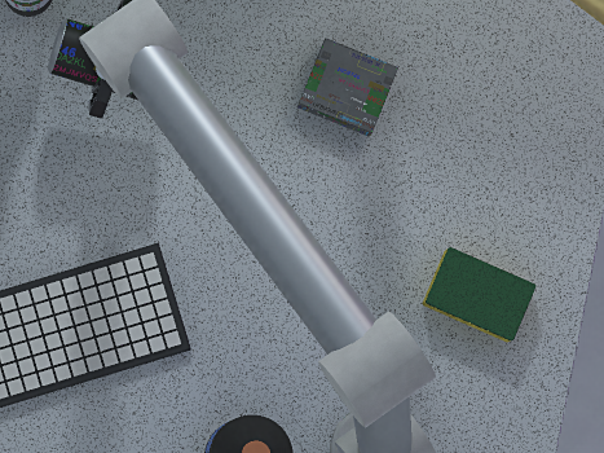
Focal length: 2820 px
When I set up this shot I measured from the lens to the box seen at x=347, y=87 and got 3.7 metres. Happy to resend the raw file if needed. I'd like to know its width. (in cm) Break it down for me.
Depth = 370.0 cm (from the question)
Opposite edges: (312, 72), (384, 102)
Size in pixels = sqrt((384 - 312)^2 + (102 - 72)^2) = 78 px
Real size = depth * size in pixels / focal length = 370.0 * 78 / 2820 = 10.2 cm
